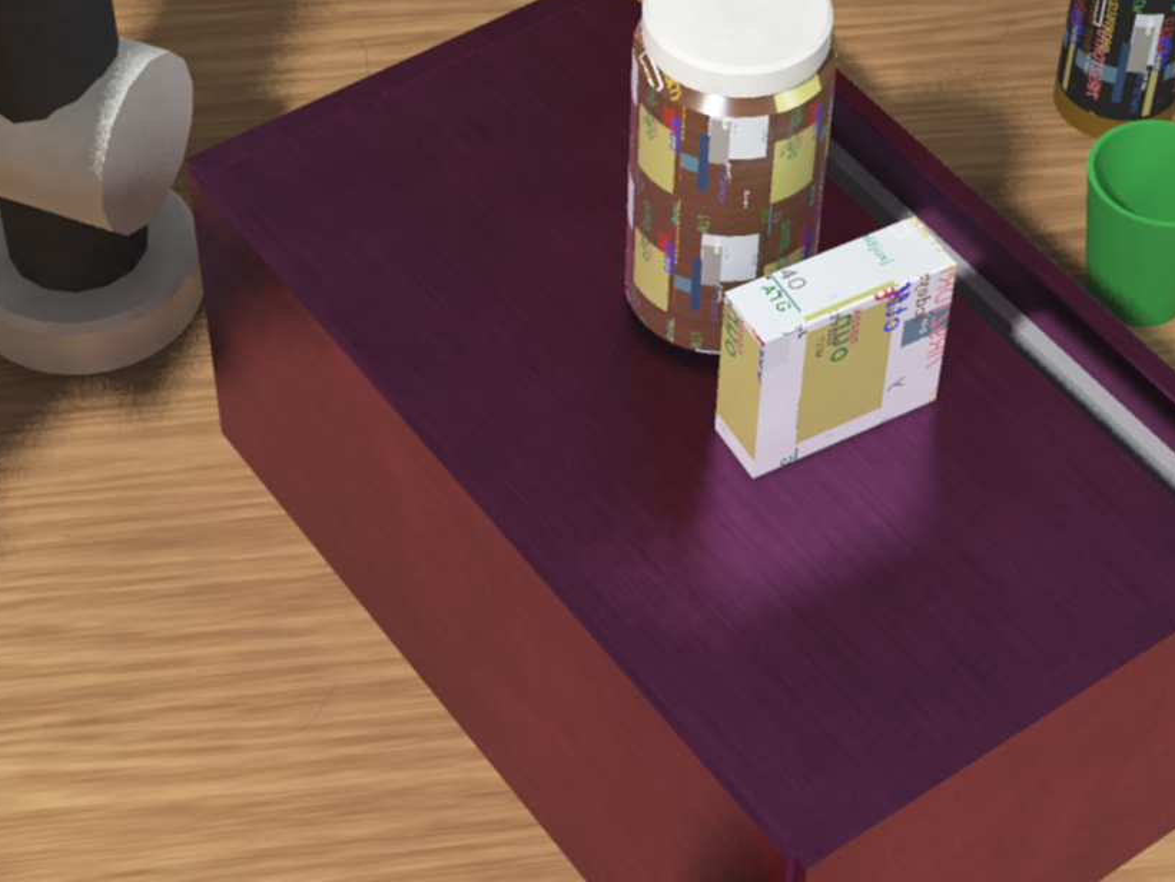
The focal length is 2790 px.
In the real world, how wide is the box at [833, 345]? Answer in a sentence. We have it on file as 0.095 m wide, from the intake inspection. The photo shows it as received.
That's given as 0.095 m.

